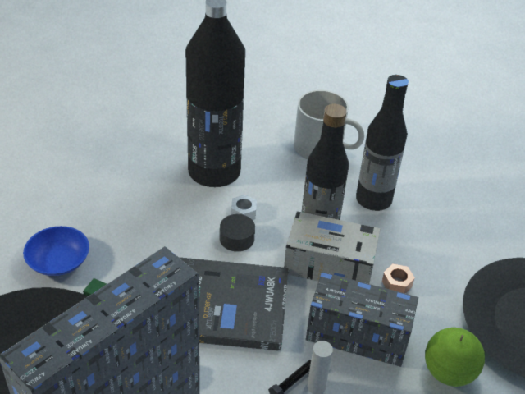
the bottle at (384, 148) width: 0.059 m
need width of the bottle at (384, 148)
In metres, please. 0.059
